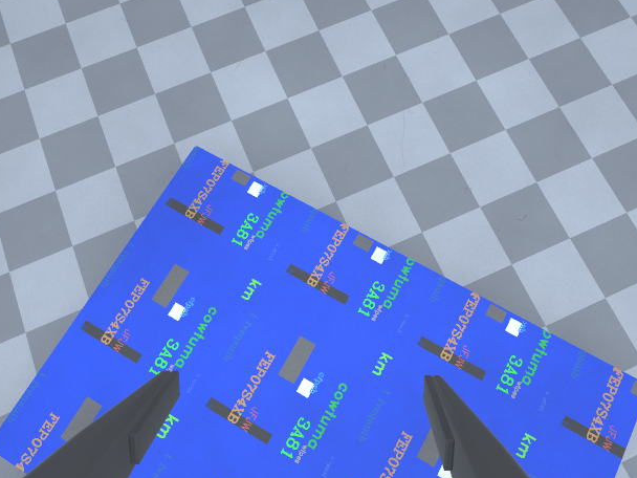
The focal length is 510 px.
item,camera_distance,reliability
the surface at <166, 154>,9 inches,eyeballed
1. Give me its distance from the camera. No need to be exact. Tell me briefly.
About 8 inches.
